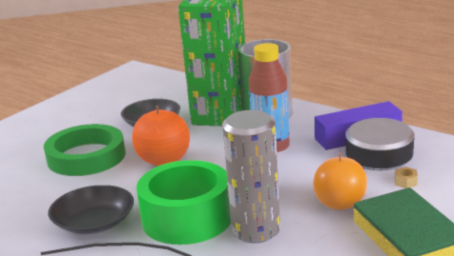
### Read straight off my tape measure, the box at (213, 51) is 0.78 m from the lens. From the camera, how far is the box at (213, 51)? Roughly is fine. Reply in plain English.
The depth at the box at (213, 51) is 0.78 m.

